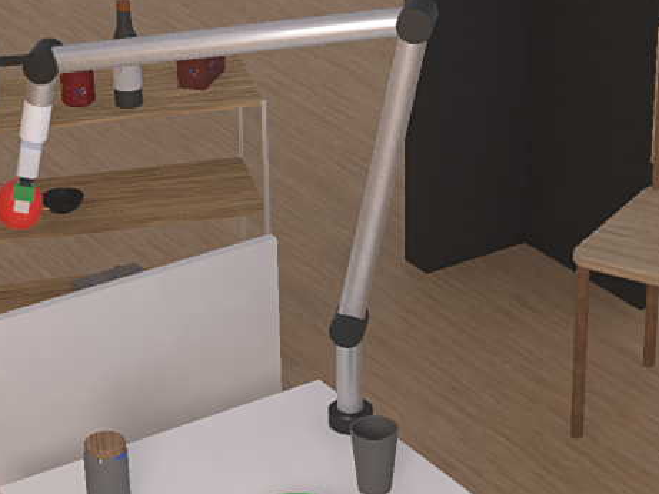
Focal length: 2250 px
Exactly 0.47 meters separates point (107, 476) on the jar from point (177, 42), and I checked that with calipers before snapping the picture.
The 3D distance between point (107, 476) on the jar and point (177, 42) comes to 0.47 meters.
